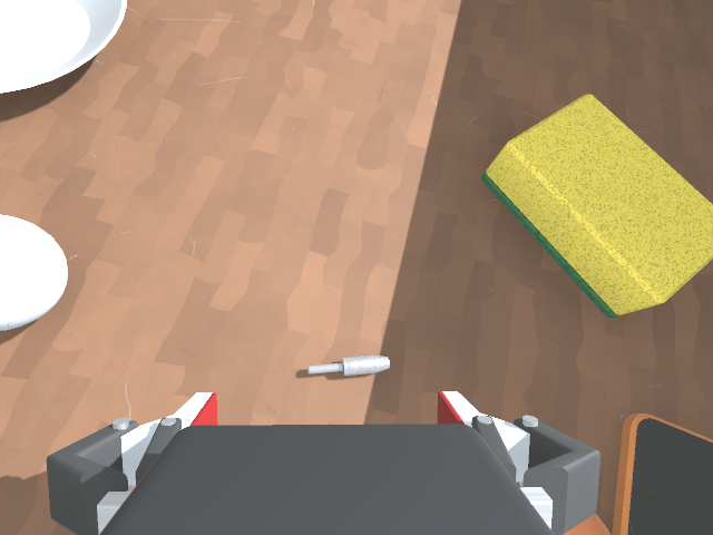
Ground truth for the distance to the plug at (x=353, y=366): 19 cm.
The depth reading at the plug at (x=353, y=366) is 19 cm.
